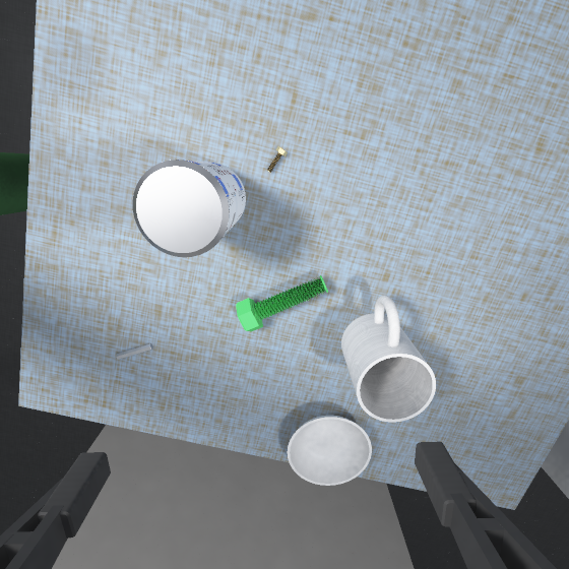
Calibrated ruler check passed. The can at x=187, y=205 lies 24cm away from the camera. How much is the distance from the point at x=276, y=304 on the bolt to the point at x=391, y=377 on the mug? 14.7cm.
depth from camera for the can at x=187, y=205 24cm.
